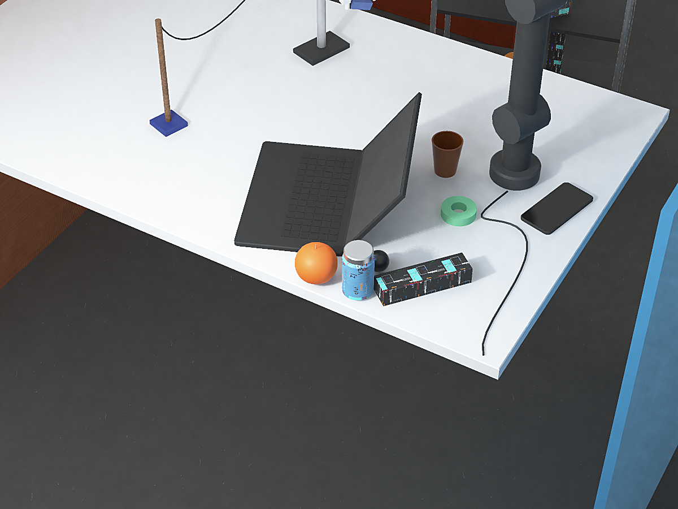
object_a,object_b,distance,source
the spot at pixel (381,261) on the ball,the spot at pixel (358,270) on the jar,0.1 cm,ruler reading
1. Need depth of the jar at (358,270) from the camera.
Estimated at 2.46 m.
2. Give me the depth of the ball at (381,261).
I'd estimate 2.55 m.
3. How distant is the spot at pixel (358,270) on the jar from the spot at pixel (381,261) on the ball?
About 0.1 m, going by the photo. Is 0.1 cm a typo?
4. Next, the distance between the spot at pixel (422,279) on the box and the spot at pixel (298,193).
0.37 m or so.
